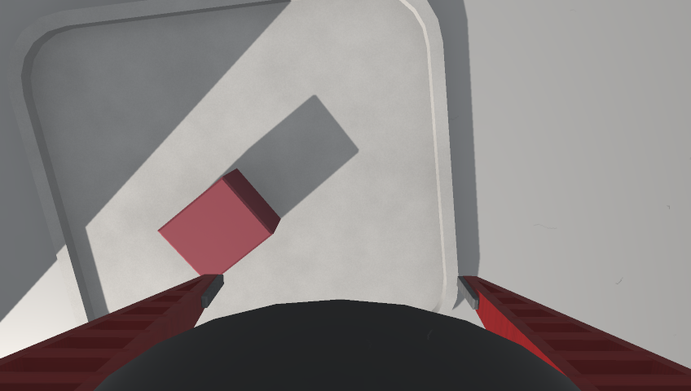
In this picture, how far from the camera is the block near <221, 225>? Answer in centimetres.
21.5
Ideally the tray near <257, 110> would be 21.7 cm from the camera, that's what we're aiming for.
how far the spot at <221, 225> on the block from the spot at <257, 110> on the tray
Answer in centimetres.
7.2
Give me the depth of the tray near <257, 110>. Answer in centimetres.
23.5
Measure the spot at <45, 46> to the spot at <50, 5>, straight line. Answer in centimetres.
2.3
